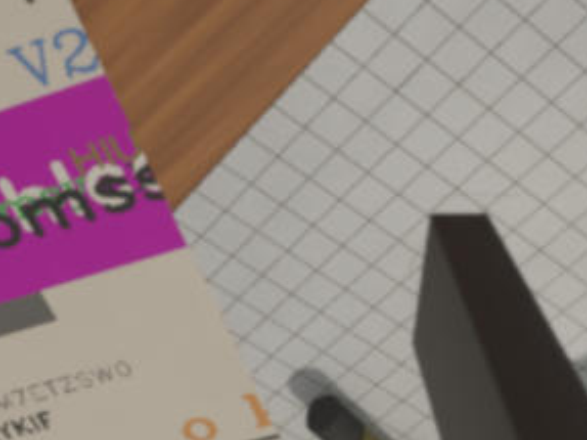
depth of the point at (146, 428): 21.7 centimeters.
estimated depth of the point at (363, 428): 21.5 centimeters.
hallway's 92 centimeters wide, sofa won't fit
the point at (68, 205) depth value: 17.7 centimeters.
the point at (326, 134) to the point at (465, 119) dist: 2.8 centimeters.
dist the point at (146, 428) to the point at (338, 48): 11.3 centimeters.
